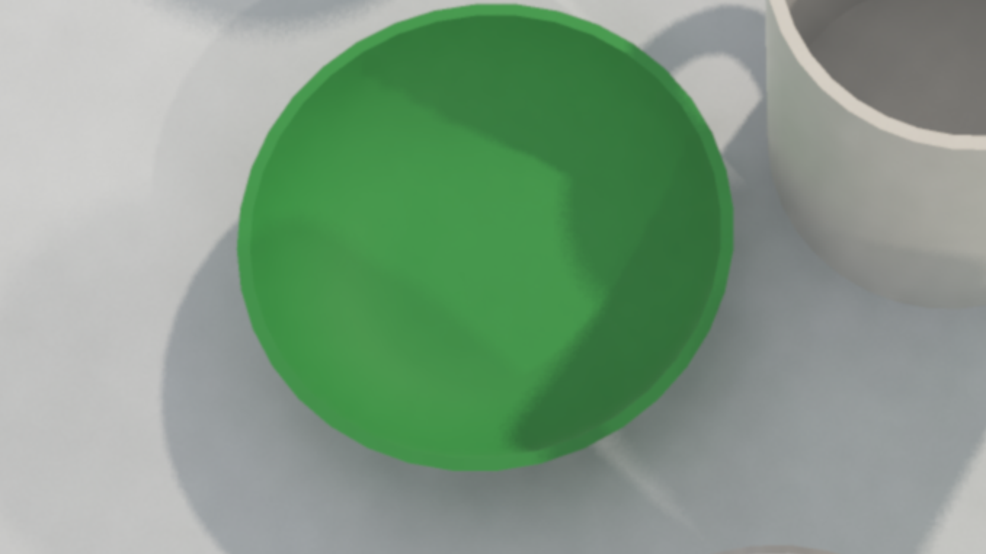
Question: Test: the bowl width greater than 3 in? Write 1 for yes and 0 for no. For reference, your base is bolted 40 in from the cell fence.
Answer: 1

